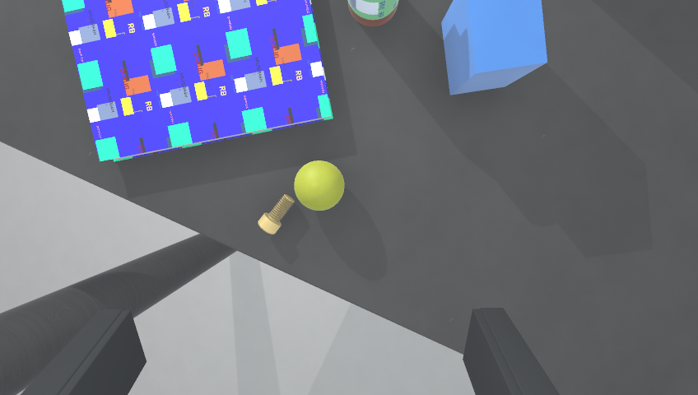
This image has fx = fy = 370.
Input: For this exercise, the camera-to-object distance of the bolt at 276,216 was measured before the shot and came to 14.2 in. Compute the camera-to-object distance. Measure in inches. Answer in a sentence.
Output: It's 14.2 in, as stated.
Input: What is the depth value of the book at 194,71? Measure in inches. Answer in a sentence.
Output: It's 13.6 in away.
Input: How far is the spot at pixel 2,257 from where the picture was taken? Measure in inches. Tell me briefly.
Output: 54.5 in.
